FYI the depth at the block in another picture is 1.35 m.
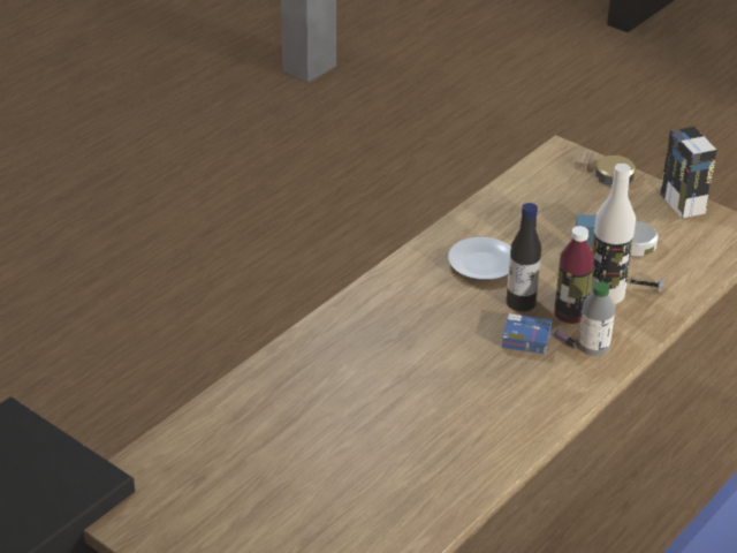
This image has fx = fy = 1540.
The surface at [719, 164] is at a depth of 5.02 m.
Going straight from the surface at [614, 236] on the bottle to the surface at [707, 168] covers 0.4 m.
